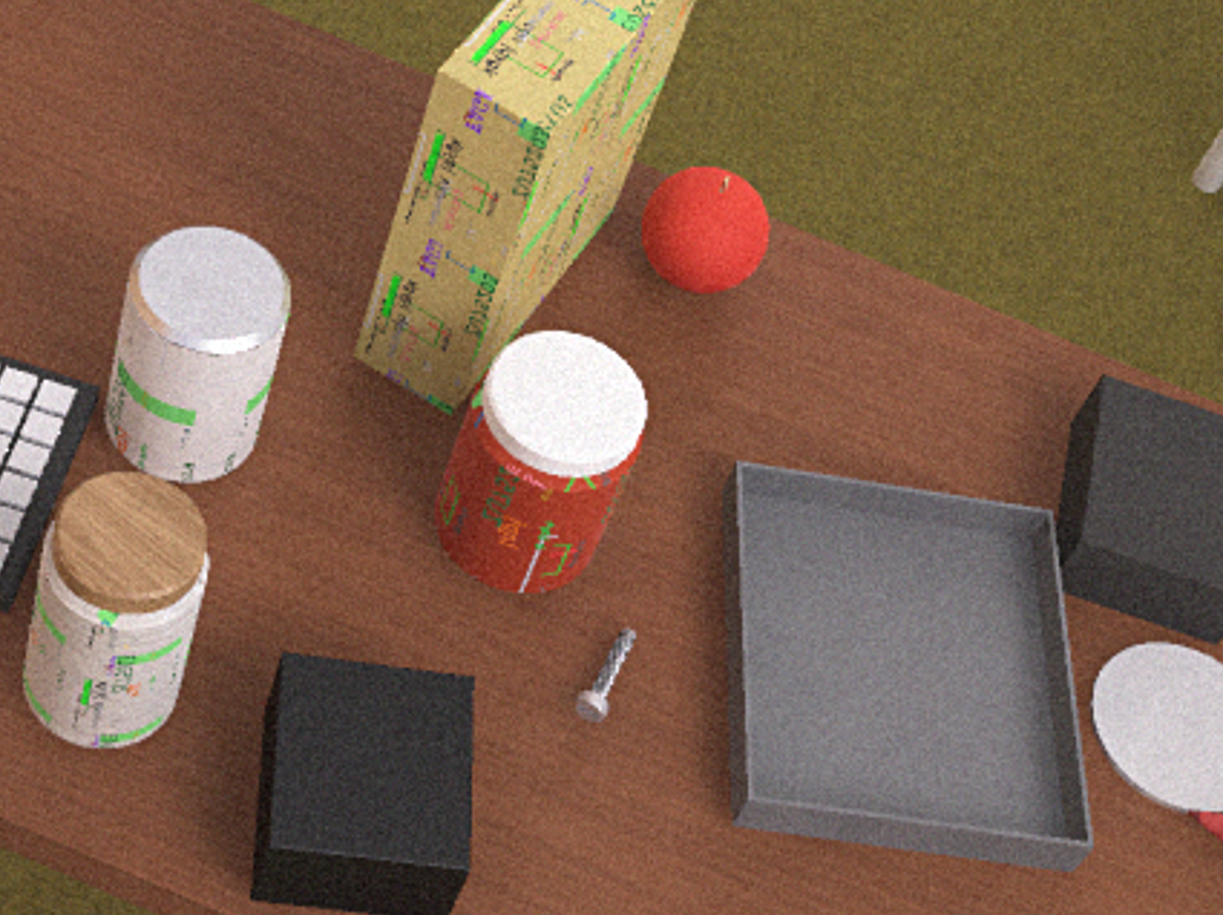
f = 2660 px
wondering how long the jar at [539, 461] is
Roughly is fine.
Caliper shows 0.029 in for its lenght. 0.029 in can't be right. It looks like about 5 in.
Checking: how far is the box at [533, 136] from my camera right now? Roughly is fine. 46 in
